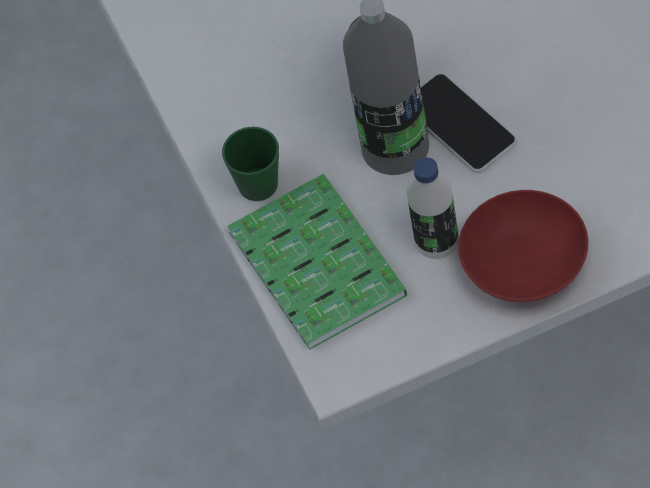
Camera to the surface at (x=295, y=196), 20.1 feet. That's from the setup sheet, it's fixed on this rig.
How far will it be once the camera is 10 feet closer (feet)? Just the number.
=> 10.1
